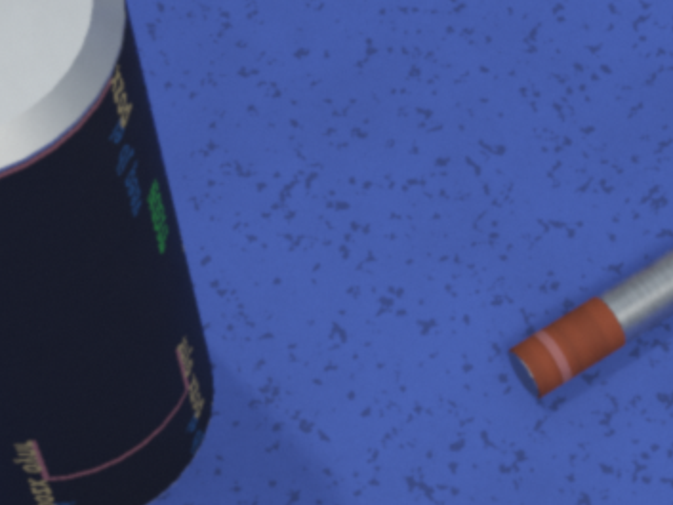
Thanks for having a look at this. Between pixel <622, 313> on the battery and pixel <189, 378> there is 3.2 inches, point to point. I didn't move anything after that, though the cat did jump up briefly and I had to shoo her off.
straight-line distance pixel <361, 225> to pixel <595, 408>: 2.3 inches
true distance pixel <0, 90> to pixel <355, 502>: 5.6 inches
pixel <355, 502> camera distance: 20.8 inches
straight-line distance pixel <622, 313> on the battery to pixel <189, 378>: 3.2 inches
